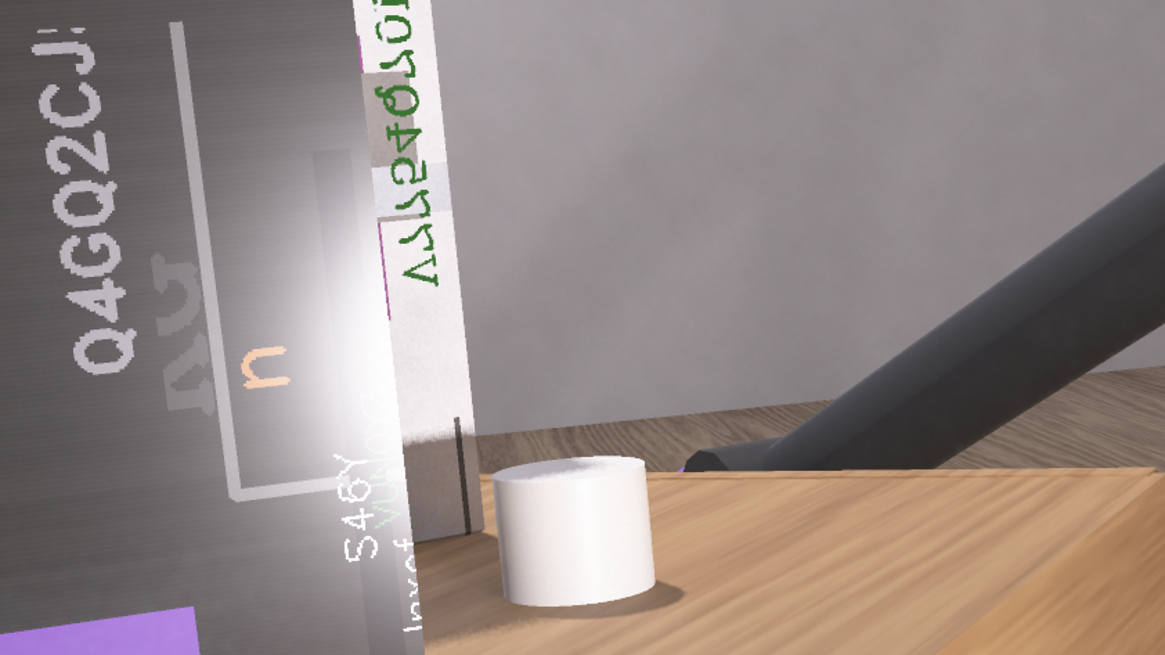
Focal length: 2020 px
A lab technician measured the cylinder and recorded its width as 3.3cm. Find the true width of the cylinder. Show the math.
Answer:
Real span ≈ 3.3 cm (from the question)
So the width is 3.3 cm.
